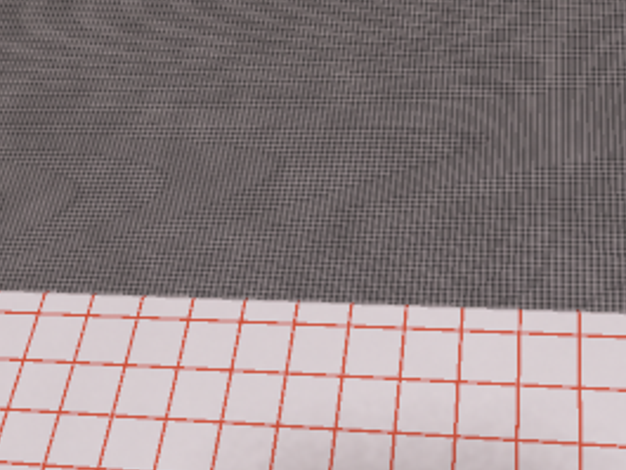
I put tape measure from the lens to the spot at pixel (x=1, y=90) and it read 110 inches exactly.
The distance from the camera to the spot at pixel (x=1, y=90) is 110 inches.
